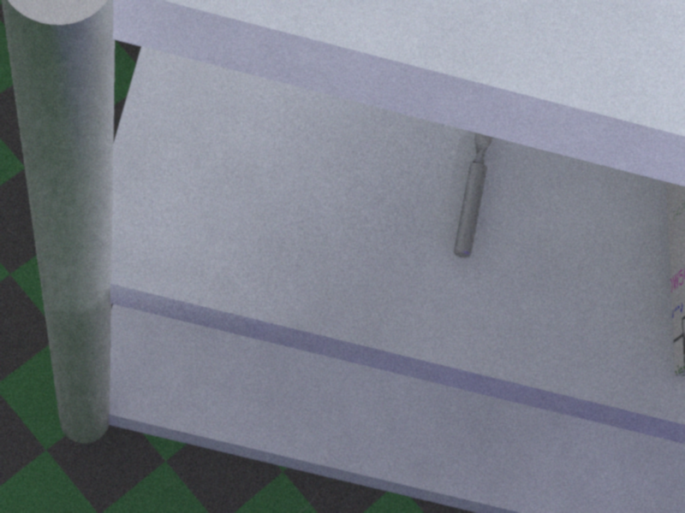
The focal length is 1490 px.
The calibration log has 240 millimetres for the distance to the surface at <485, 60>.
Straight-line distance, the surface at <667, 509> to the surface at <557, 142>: 329 millimetres.
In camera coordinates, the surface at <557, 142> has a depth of 253 millimetres.
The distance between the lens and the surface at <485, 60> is 240 millimetres.
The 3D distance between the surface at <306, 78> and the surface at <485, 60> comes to 31 millimetres.
